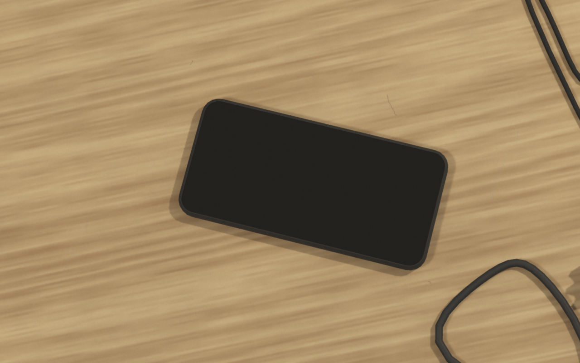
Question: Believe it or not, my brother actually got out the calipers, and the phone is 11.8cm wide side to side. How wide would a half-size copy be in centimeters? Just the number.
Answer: 5.9

